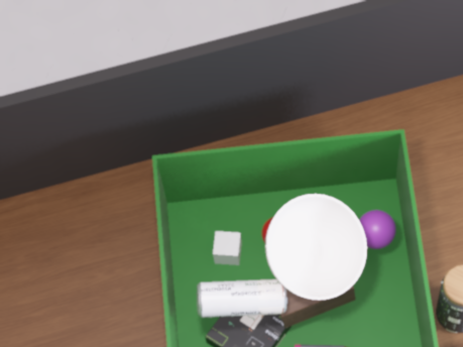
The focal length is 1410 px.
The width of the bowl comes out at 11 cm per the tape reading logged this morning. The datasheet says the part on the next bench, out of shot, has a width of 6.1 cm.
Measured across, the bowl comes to 11 cm.
